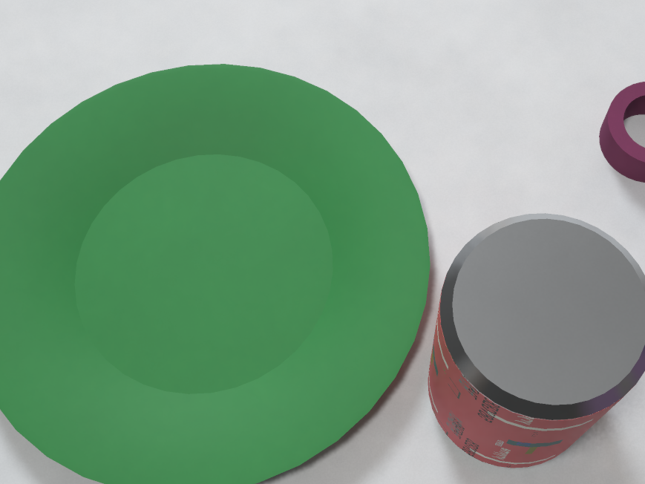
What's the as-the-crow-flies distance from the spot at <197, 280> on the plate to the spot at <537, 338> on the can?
18.6 centimetres
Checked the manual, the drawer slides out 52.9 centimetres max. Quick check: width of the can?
7.2 centimetres
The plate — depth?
40.7 centimetres
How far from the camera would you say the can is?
28.7 centimetres
